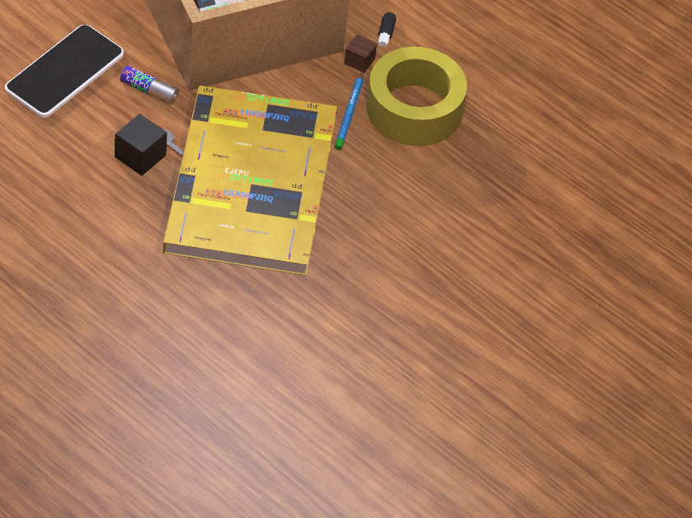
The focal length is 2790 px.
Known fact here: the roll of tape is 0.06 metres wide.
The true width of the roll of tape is 0.06 metres.
